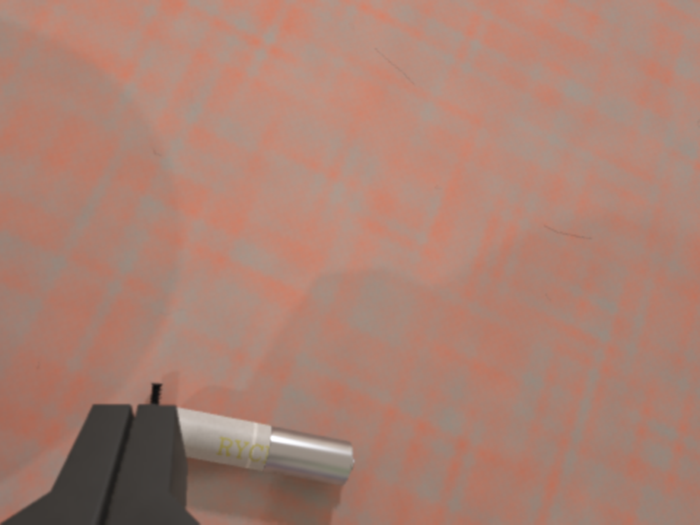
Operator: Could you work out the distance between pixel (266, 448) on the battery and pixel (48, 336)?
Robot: 59 mm.
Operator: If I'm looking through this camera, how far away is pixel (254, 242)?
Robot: 171 mm.
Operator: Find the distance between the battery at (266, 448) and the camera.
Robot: 150 mm.
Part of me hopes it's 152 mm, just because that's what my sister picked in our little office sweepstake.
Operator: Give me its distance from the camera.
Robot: 150 mm.
